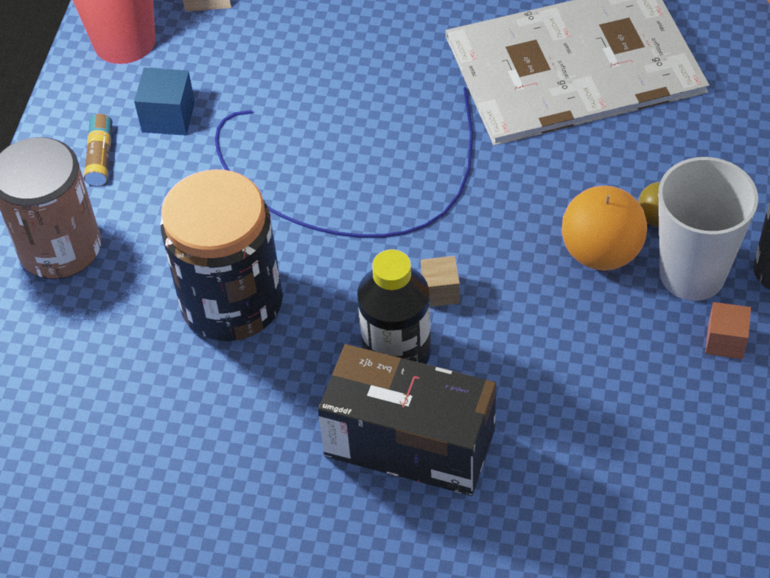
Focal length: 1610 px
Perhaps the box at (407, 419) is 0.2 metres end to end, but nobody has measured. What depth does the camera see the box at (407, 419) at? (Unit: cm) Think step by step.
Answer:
Actual span ≈ 13.7 cm
Edges: (323, 396), (490, 440)
Apparent span = sqrt((490 - 323)^2 + (440 - 396)^2) = 173 px
Depth = focal length * actual span / apparent span = 1610 * 13.7 / 173 = 127.5 cm
